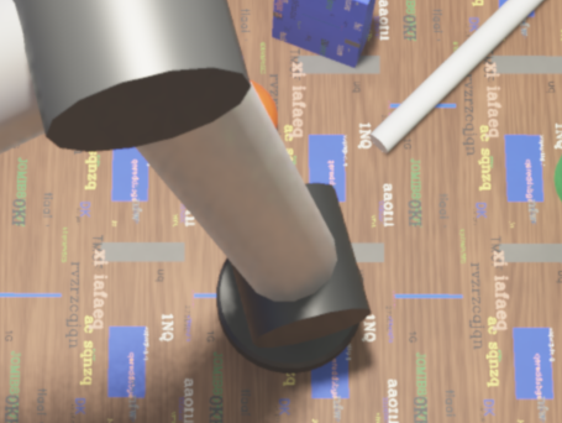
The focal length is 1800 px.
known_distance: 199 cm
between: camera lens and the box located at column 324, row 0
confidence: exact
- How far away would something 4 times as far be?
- That would be 796 cm.
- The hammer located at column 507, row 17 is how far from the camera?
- The camera is 214 cm from the hammer located at column 507, row 17.
